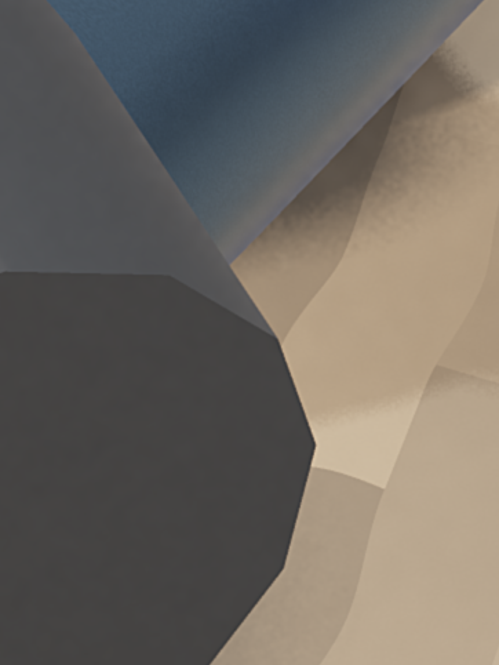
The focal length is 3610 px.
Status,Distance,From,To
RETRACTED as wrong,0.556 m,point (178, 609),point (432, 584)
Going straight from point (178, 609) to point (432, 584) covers 0.32 m.
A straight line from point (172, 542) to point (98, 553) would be 0.011 m long.
